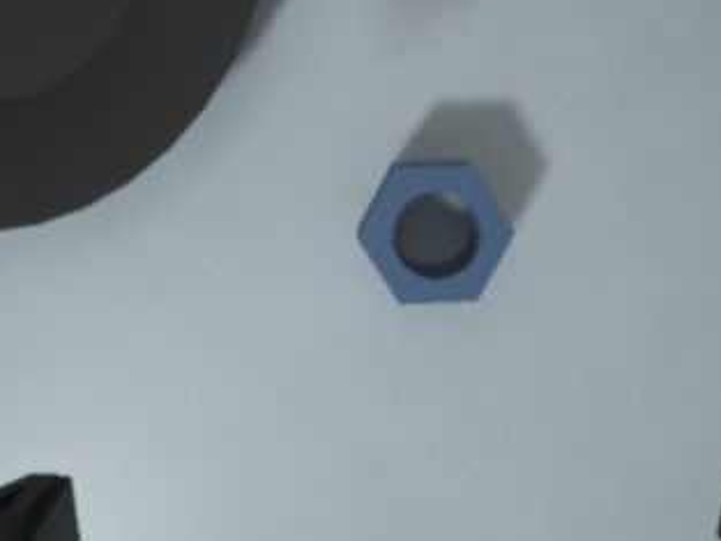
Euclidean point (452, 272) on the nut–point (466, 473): 61 millimetres
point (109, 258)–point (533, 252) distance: 109 millimetres
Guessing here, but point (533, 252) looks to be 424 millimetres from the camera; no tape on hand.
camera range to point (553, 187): 209 millimetres
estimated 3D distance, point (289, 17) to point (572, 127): 76 millimetres
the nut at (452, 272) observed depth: 200 millimetres
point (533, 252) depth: 213 millimetres
